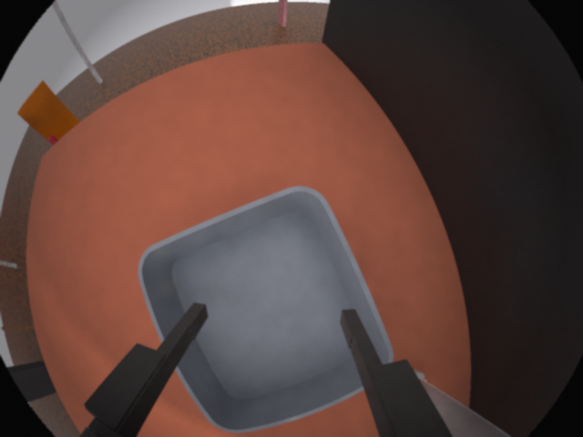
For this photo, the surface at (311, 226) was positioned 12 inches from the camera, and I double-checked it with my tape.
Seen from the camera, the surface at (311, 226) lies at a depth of 12 inches.
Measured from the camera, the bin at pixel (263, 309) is 10 inches away.
